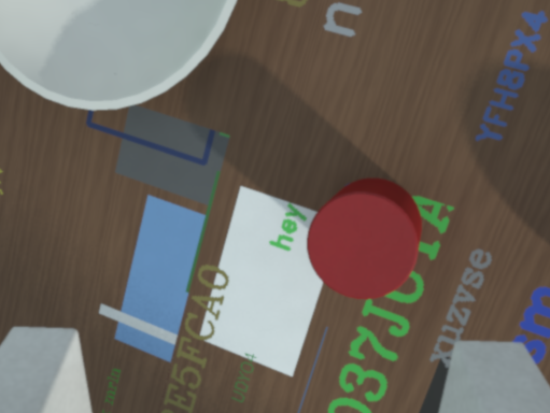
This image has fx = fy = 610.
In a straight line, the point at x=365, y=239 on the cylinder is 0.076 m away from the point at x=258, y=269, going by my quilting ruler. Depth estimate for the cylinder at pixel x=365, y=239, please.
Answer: The depth is 0.236 m.
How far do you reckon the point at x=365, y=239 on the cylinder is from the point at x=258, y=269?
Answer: The stated value is 0.076 m.
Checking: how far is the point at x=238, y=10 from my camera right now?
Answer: That's 0.278 m.
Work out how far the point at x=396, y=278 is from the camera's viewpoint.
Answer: It's 0.236 m away.
